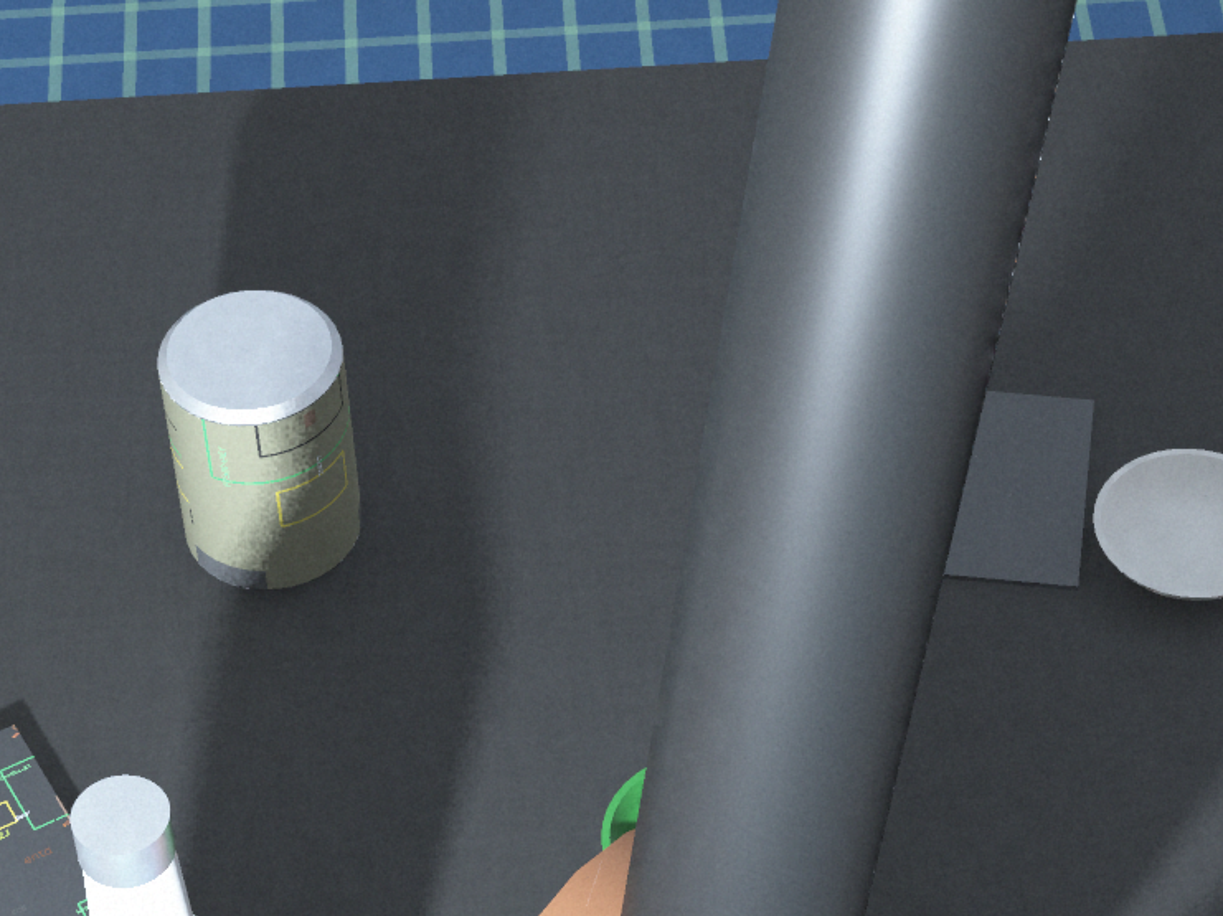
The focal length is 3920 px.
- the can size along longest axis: 0.4ft
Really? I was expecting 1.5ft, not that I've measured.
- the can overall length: 0.4ft
